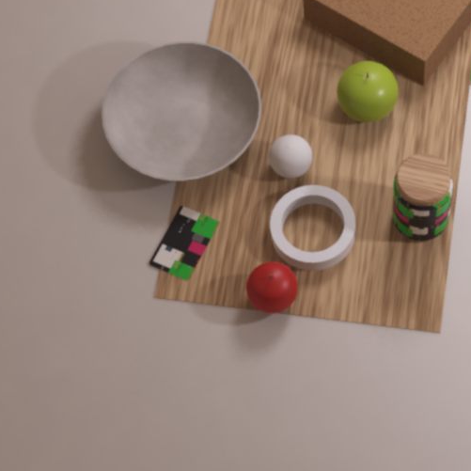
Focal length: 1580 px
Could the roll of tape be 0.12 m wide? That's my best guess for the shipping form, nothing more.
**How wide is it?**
Something like 0.1 m.

